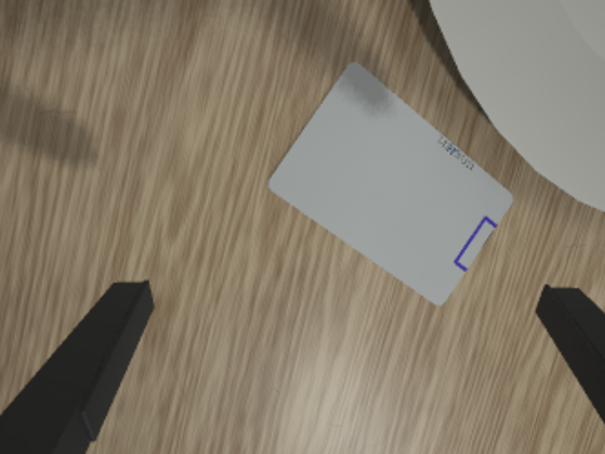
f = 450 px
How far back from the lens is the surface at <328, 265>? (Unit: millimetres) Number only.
168
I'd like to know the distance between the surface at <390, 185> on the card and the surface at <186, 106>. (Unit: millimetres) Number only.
77
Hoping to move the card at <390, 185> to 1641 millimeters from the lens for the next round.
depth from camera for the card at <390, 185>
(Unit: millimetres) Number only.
167
